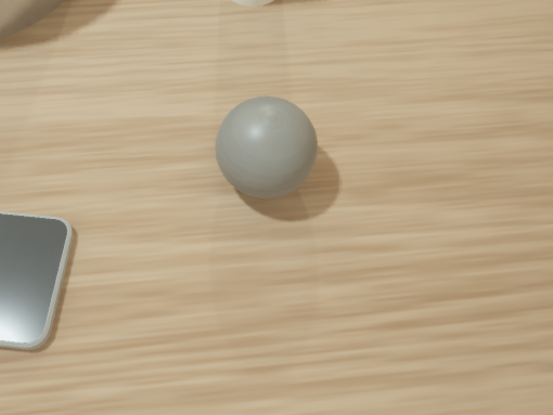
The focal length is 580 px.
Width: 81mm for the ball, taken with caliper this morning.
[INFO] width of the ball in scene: 81mm
